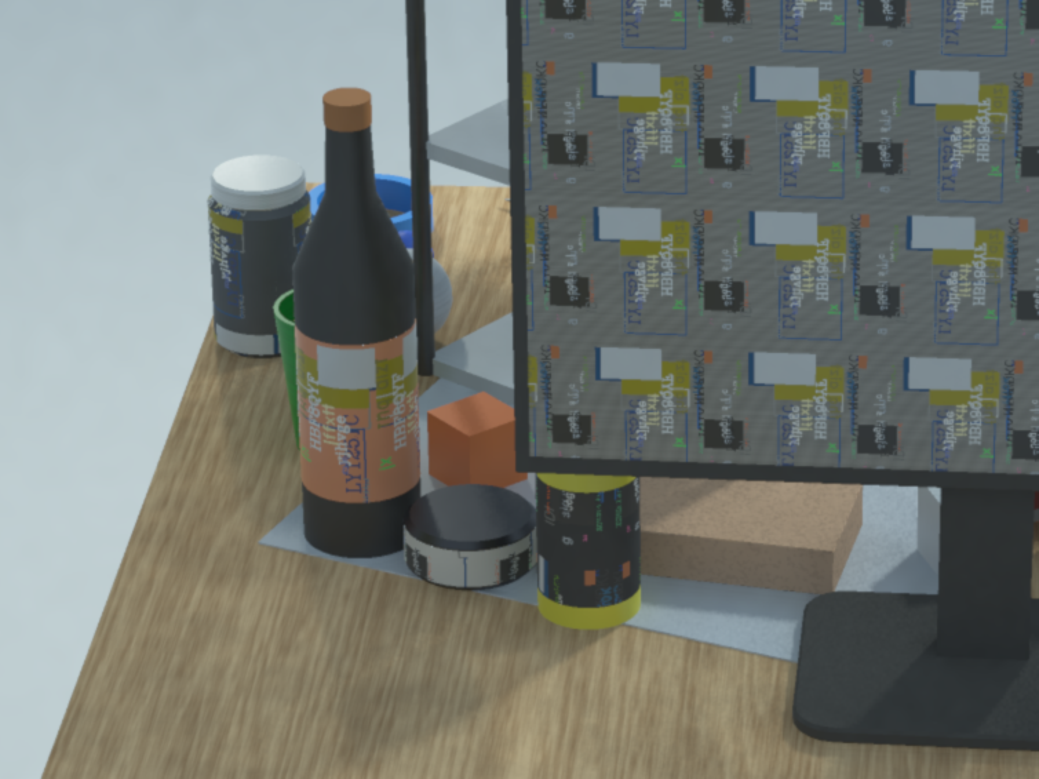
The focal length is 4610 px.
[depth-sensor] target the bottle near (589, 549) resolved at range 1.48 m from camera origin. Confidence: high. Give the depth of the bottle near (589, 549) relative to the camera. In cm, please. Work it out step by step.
Distance from the camera = 148.0 cm (from the question)
No estimate is needed, so the answer is 148.0 cm.
